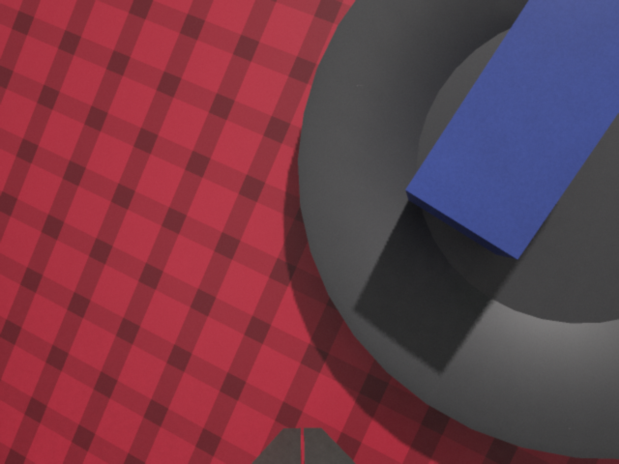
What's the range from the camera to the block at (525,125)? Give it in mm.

About 132 millimeters

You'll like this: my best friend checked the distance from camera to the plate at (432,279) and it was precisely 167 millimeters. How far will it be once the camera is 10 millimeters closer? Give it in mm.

157 millimeters

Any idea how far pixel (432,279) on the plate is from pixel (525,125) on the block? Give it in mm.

About 57 millimeters

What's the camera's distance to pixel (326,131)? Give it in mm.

About 168 millimeters

